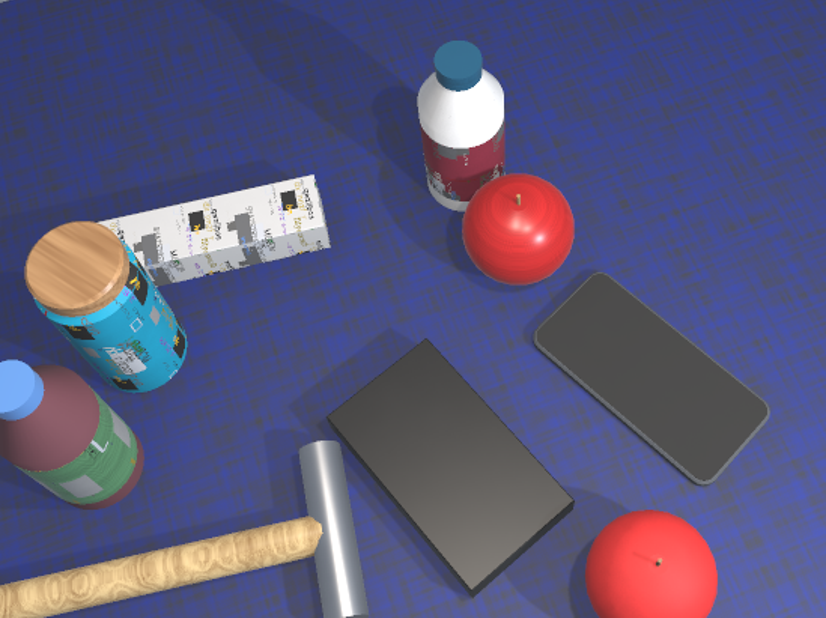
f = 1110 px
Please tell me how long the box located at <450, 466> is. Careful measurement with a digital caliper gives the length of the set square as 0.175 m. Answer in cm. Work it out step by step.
Distance ≈ 70.1 cm
Endpoints: (374, 379), (525, 551)
Apparent span = √((525 − 374)² + (551 − 379)²) = 229 px
True span = distance × apparent span ÷ focal length = 70.1 × 229 ÷ 1110 = 14.5 cm
